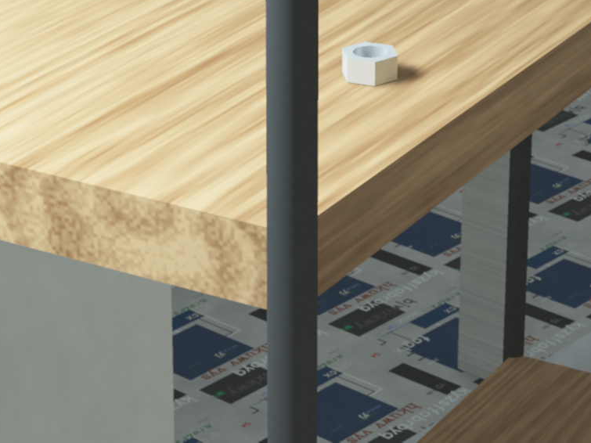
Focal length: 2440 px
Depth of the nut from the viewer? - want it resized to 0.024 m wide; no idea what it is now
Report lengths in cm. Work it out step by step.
Physical size: about 1.0 cm
Edge pixels: (342, 64), (397, 64)
Size in pixels = 397 - 342 = 55 px
Distance = focal length * physical size / size in pixels = 2440 * 1.0 / 55 = 44.4 cm
